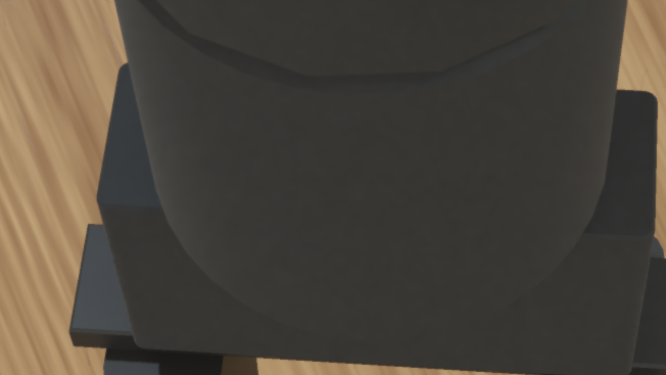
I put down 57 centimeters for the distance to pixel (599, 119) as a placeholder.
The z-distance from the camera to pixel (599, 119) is 26.5 centimeters.
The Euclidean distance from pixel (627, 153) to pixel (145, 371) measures 8.7 centimeters.
